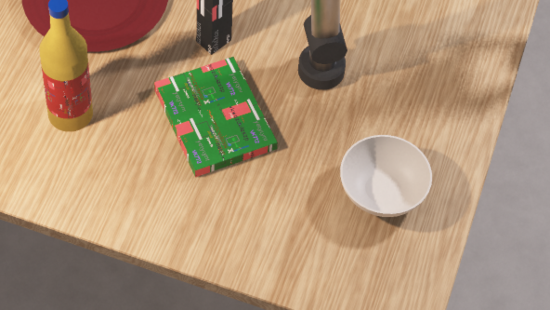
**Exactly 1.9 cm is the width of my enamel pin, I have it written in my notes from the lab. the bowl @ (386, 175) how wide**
Just about 15 cm.

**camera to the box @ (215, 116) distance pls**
I'd say 253 cm.

